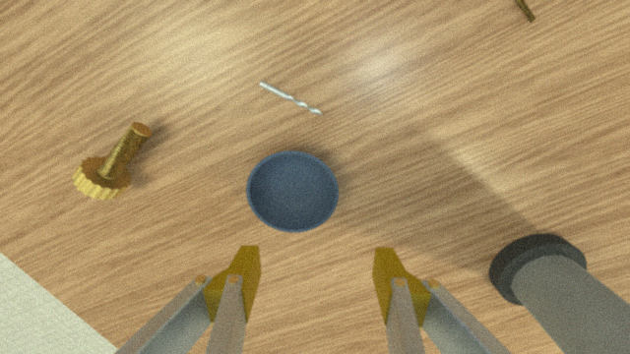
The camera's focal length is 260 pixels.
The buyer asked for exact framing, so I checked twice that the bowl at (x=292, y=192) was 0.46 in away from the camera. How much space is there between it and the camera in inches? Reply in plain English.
About 9.9 in, going by the photo. Is 0.46 in a typo?

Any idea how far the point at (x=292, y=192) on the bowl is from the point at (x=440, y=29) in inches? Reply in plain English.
Around 7.2 in, point to point.

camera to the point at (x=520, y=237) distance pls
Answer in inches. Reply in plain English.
Roughly 10.9 in.

